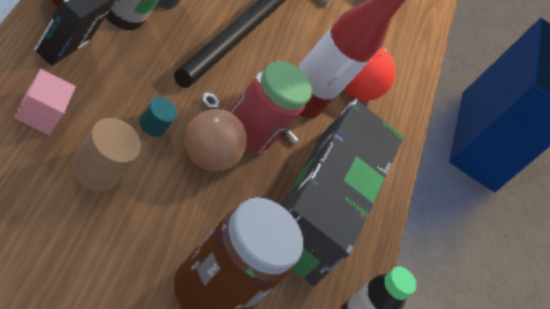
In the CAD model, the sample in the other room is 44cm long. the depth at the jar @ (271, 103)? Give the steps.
True size ≈ 8.9 cm
Edge pixels: (246, 130), (299, 70)
Size in the image = √((299 - 246)² + (130 - 70)²) = 80 px
Focal length ≈ 1040 px
Depth = focal length · true size / size in the image = 1040 · 8.9 / 80 = 115.7 cm
